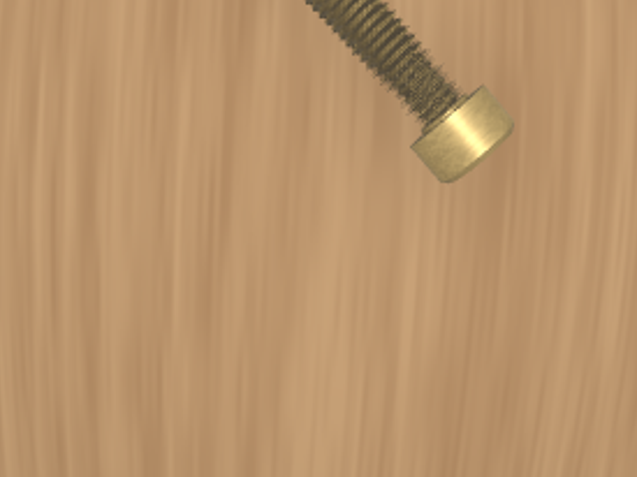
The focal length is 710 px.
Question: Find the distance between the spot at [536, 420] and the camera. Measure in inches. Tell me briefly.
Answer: It's about 9.6 inches away.

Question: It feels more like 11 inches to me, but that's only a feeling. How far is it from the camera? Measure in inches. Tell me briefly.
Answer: About 9.6 inches from the camera.

